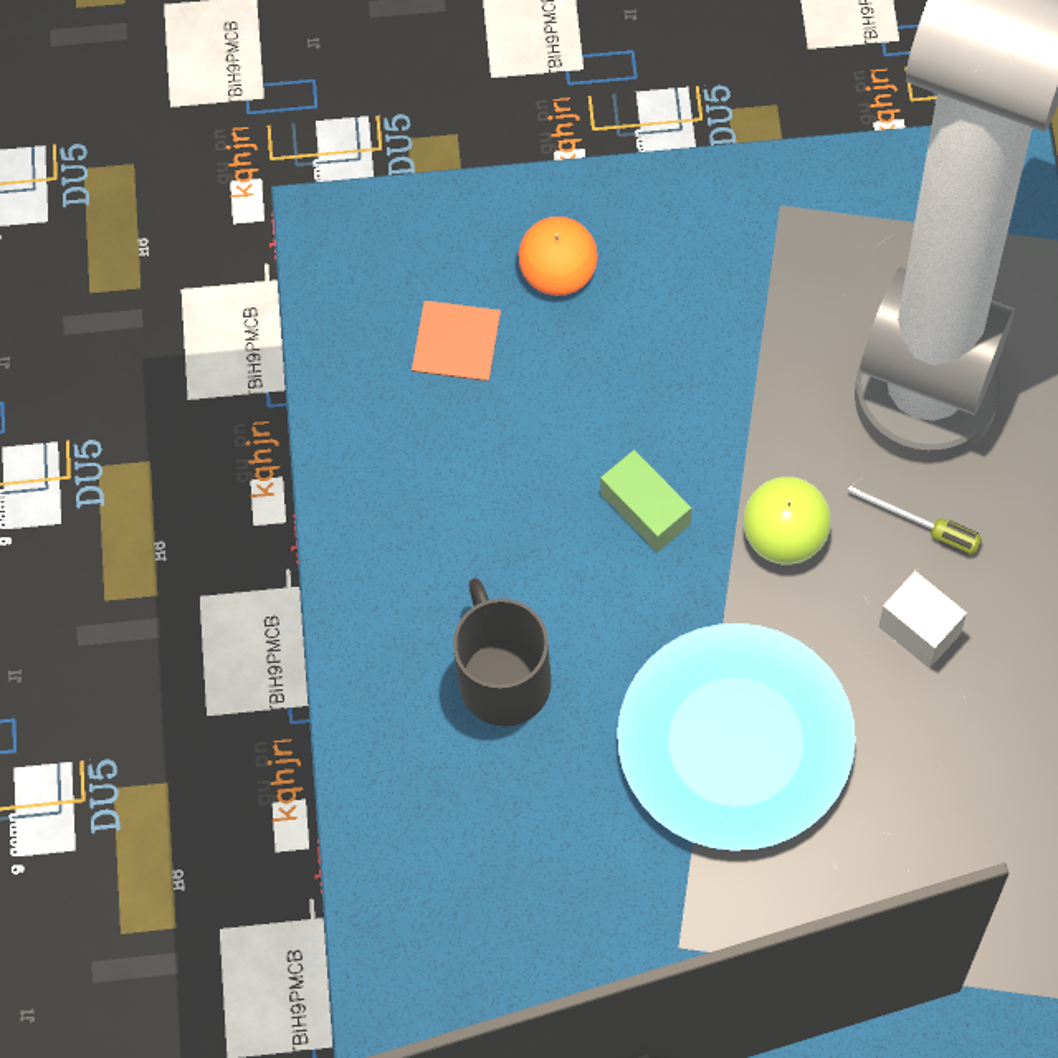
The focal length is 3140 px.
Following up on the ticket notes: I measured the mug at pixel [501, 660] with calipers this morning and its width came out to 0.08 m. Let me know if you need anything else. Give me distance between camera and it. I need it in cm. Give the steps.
Real size ~ 8.0 cm (given)
Endpoints: (455, 655), (548, 647)
Apparent size = sqrt((548 - 455)**2 + (655 - 647)**2) = 93 px
Distance = focal length * real size / apparent size = 3140 * 8.0 / 93 = 270.1 cm
